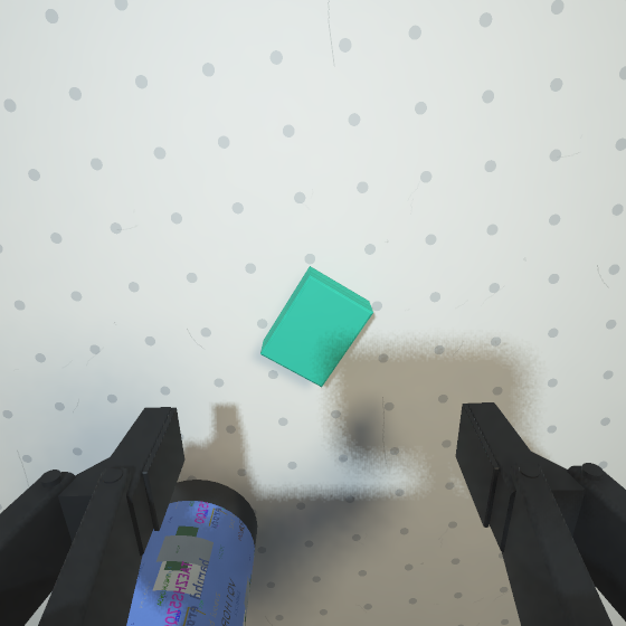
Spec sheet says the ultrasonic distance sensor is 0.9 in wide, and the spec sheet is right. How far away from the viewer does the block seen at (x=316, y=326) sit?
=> 7.7 in or so.
